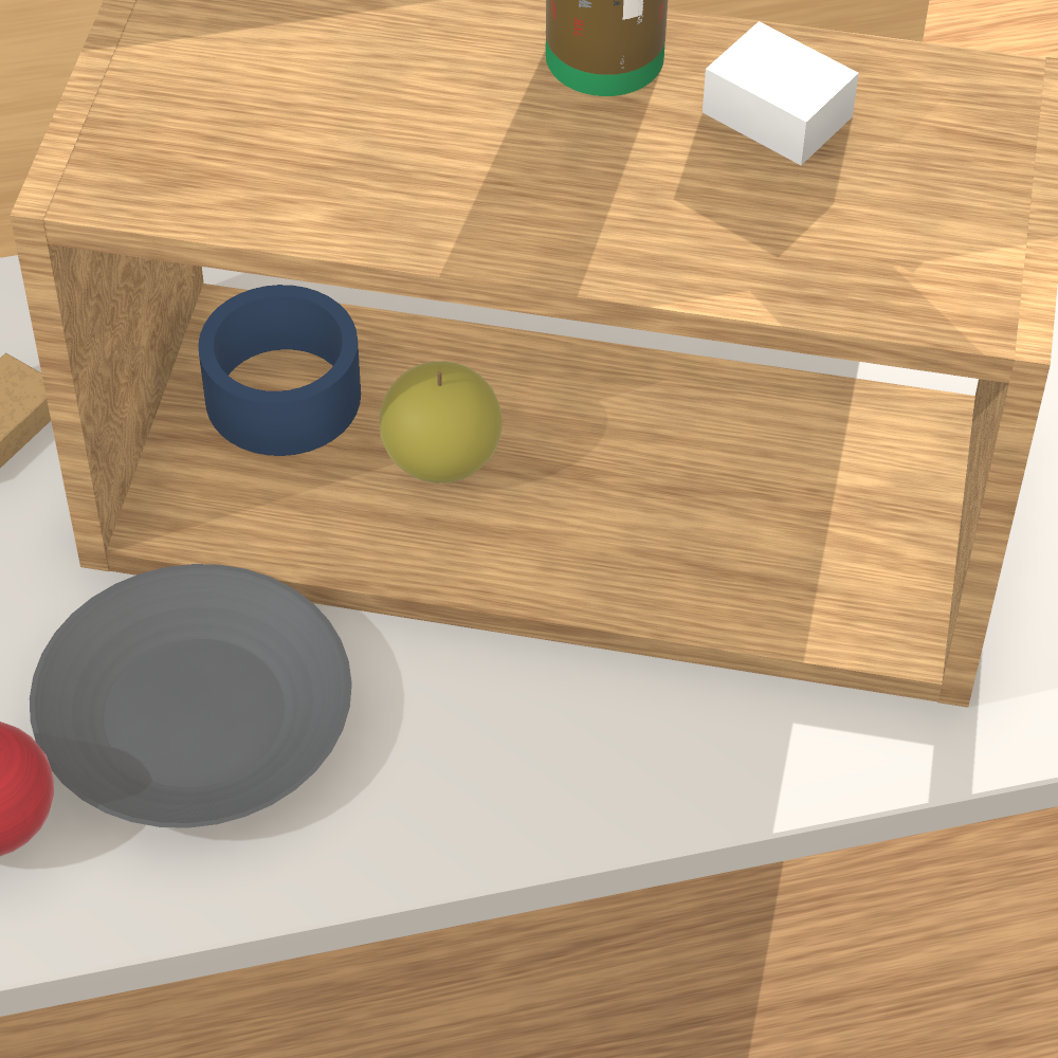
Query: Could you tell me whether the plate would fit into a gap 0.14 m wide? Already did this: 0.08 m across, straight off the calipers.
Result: Yes
